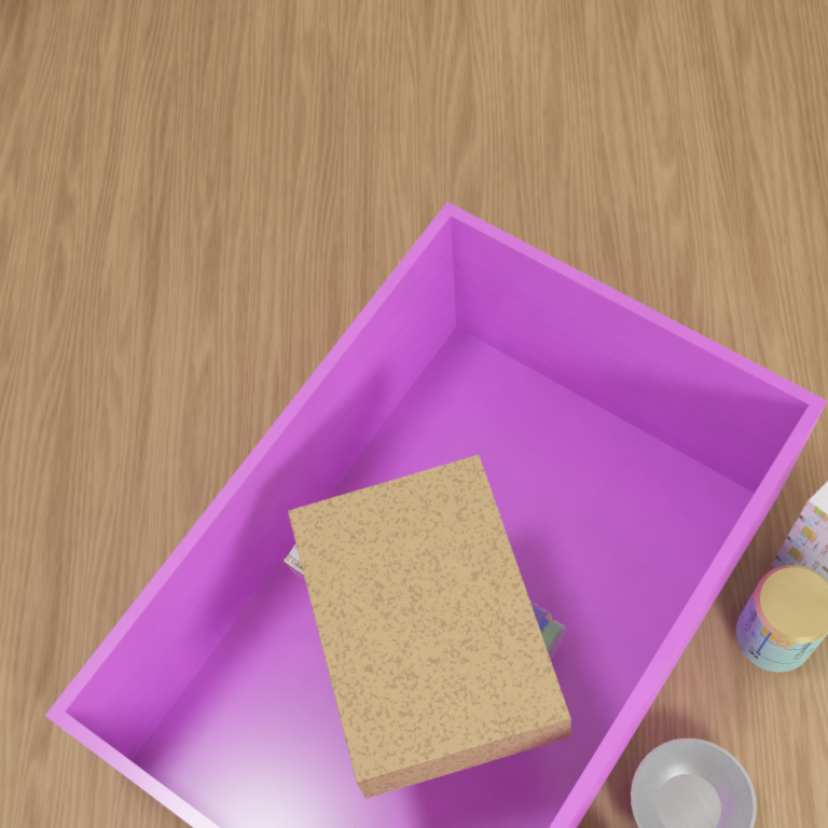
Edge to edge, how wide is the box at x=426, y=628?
Just about 17.5 cm.
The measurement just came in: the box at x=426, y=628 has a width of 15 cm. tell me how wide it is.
15 cm
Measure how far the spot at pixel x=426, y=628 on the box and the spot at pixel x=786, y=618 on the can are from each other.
It comes to 29 cm.
